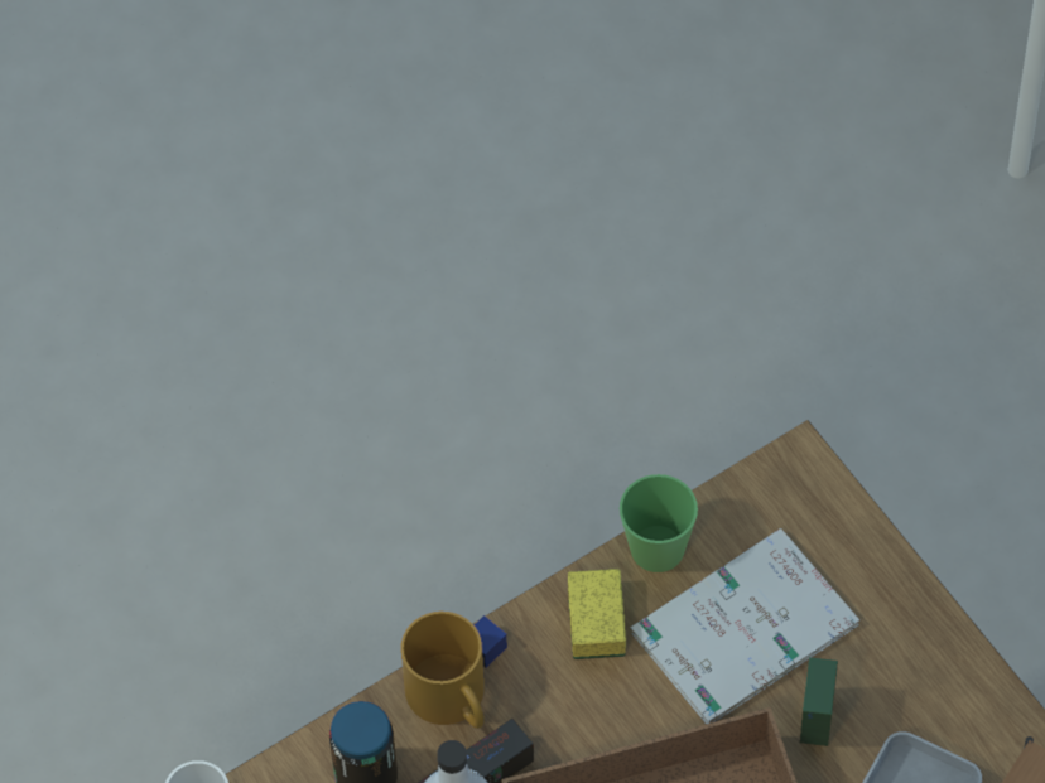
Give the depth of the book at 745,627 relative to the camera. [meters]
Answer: 4.56
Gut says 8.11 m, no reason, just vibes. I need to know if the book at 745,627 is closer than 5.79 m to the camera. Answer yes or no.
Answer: yes
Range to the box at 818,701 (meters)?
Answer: 4.44
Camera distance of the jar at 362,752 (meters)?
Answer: 4.36
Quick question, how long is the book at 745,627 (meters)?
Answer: 0.21
